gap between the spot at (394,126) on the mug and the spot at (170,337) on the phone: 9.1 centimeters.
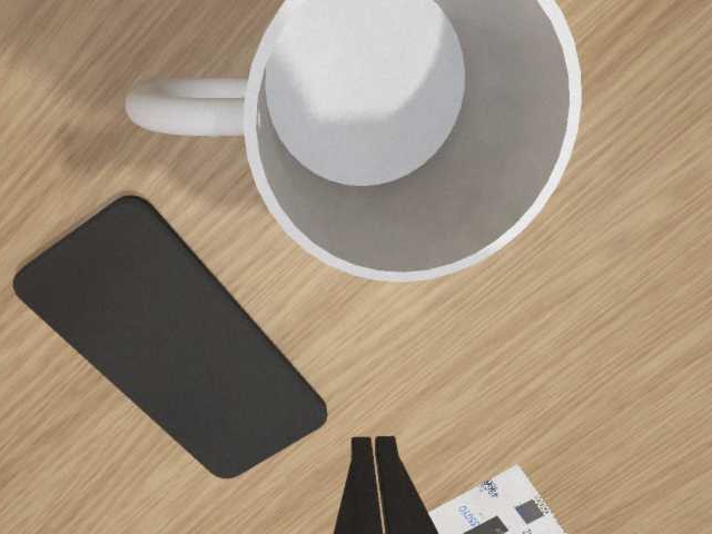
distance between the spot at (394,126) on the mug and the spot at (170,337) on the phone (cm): 9.1
